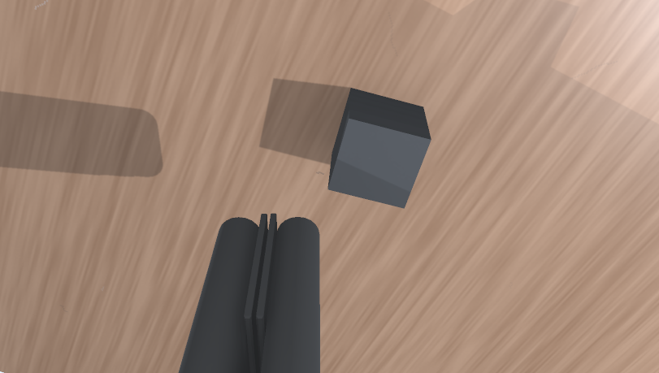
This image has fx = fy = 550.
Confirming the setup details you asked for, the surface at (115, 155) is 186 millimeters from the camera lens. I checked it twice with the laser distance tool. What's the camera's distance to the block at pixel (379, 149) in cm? 15.3
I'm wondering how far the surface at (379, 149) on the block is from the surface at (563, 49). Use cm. 6.2
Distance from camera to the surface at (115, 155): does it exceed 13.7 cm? yes
